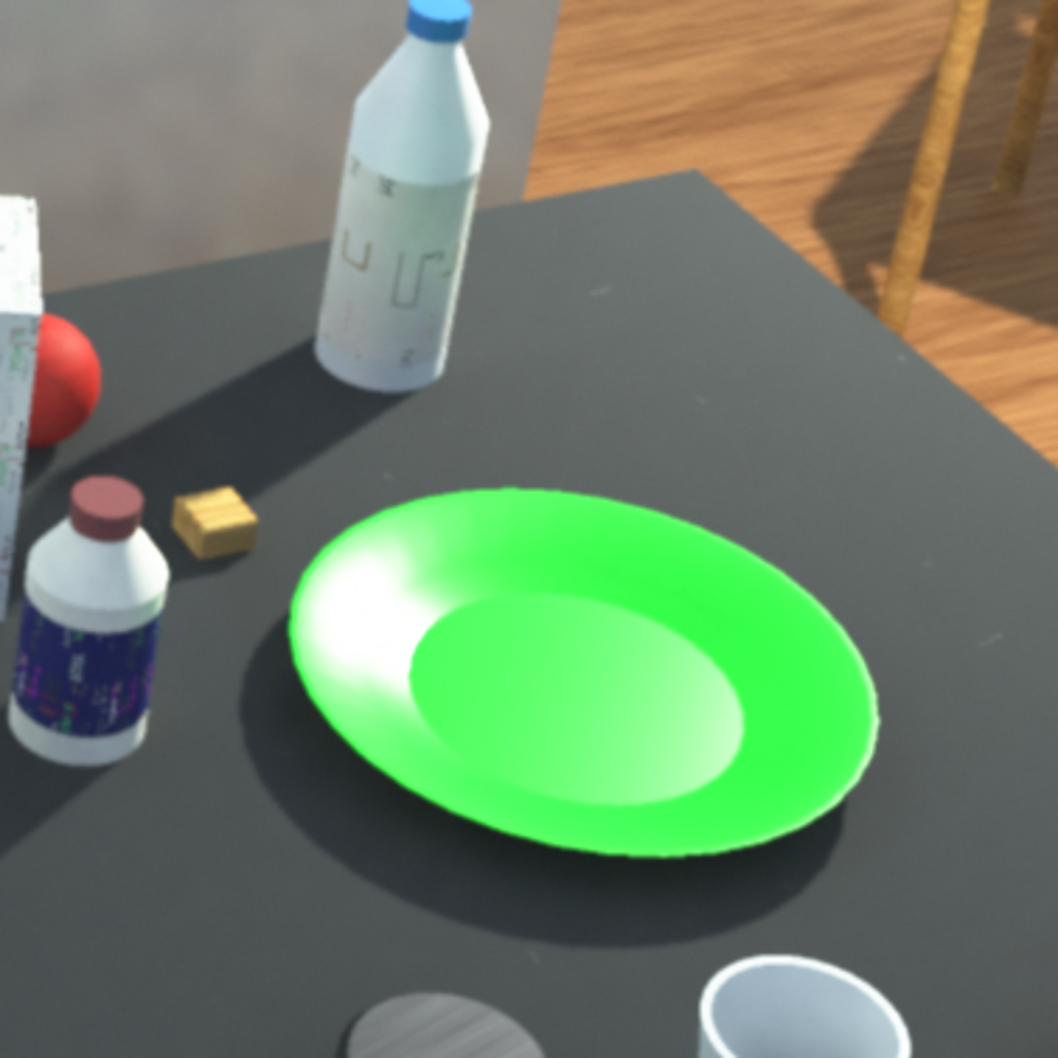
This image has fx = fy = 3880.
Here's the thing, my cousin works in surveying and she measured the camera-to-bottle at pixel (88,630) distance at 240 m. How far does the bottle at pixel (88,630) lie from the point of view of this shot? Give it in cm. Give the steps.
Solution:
240 m can't be right, so I'll go by the picture.
True size ≈ 12.8 cm
Opposite edges: (70, 761), (110, 477)
Apparent size = √((110 − 70)² + (761 − 477)²) = 287 px
Depth = focal length × true size ÷ apparent size = 3880 × 12.8 ÷ 287 = 173.0 cm
